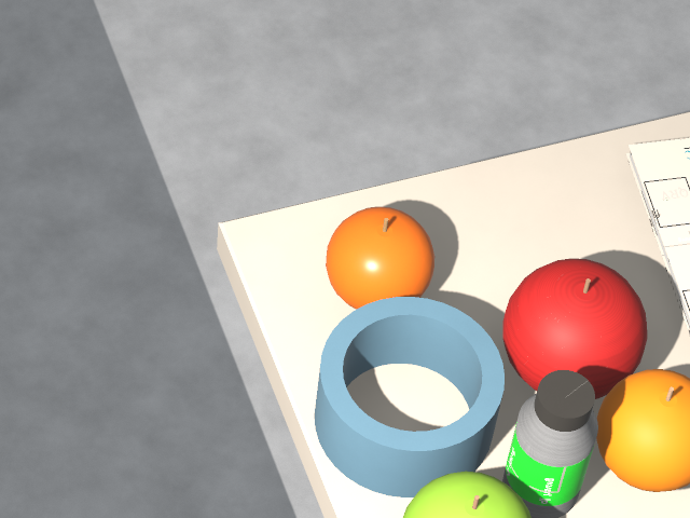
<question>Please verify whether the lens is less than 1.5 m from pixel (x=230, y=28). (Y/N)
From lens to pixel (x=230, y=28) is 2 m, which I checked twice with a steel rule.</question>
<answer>N</answer>
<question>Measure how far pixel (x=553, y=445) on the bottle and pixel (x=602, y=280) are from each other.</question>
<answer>0.1 m</answer>
